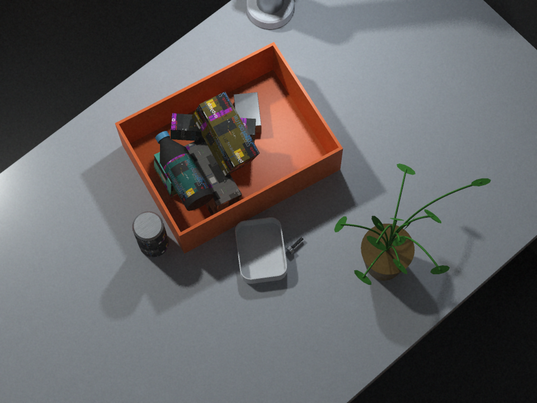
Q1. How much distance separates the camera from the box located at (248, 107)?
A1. 247 centimeters

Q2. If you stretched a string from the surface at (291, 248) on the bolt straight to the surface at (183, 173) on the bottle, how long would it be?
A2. 29 centimeters

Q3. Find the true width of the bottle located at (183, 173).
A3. 7 centimeters

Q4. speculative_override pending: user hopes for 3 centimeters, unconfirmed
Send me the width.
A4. 7 centimeters

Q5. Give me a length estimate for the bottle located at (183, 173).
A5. 18 centimeters

